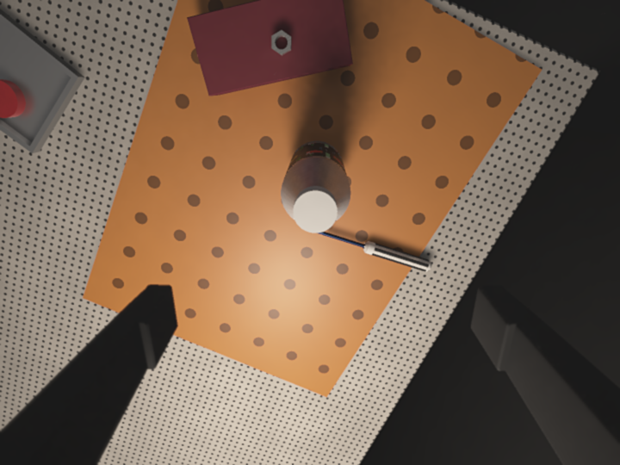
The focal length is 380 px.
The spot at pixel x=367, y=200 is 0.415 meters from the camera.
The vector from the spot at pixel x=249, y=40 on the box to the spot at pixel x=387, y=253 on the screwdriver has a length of 0.249 meters.
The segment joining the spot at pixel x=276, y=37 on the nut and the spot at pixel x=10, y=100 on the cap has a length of 0.272 meters.
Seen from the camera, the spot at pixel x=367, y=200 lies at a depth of 0.415 meters.
